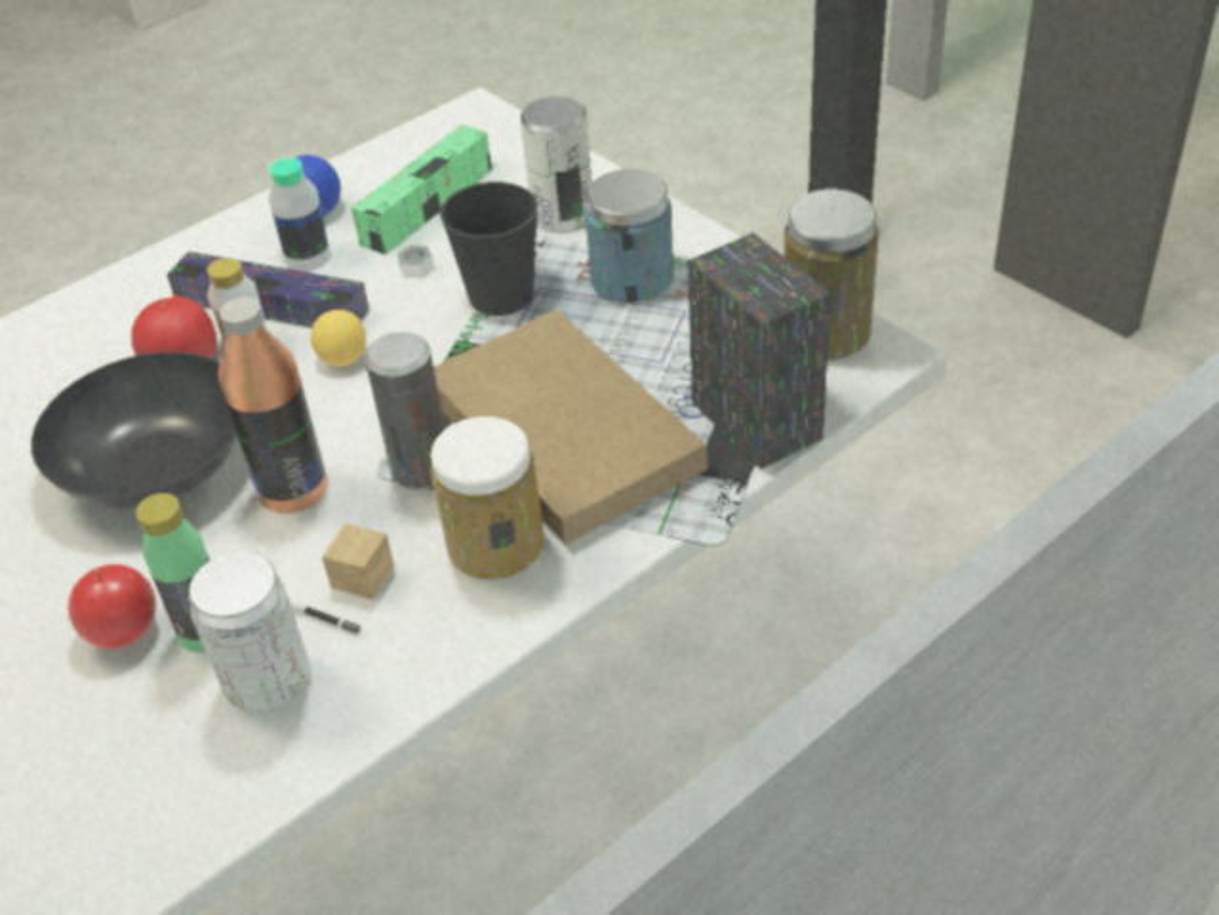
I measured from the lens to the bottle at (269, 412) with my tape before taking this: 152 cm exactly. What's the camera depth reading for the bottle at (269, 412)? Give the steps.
Depth ≈ 152.0 cm, as given
There's nothing to calculate: the depth is 152.0 cm.
